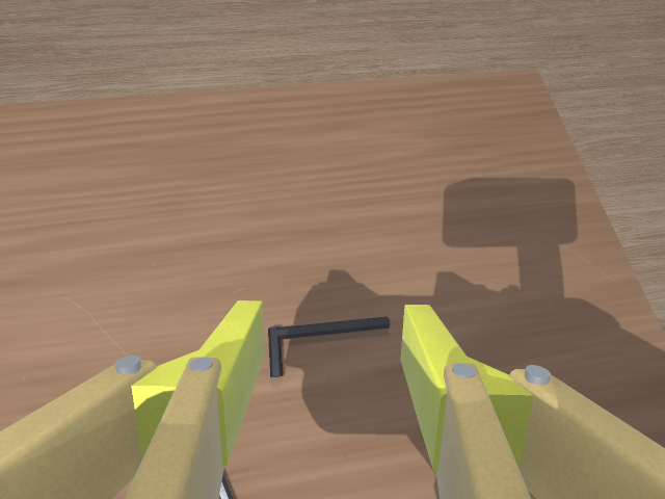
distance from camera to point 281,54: 1.487 m
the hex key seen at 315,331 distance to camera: 0.195 m
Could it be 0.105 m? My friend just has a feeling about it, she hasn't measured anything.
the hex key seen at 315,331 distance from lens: 0.195 m
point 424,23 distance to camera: 1.606 m
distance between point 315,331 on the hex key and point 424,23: 1.772 m
